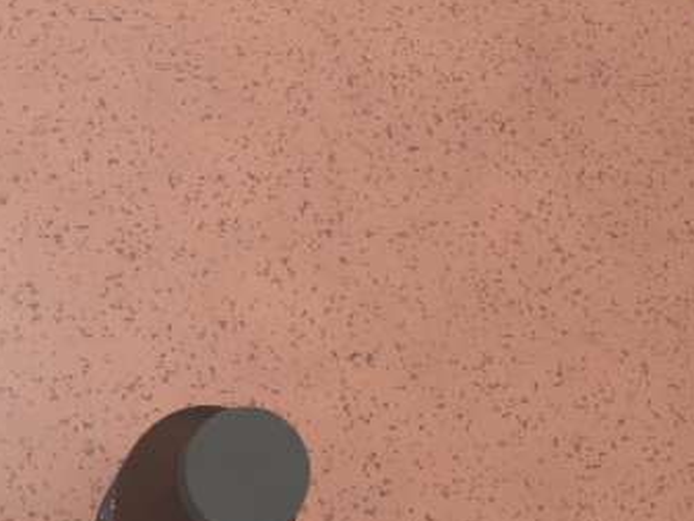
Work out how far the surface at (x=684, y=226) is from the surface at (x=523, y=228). 10 cm.
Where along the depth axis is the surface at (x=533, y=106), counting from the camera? 49 cm.
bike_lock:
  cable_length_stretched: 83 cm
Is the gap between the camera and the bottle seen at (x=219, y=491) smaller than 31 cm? Yes.
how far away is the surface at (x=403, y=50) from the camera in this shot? 48 cm.
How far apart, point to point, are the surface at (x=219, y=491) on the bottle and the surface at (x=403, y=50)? 34 cm.
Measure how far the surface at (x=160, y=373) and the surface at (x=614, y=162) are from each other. 28 cm.
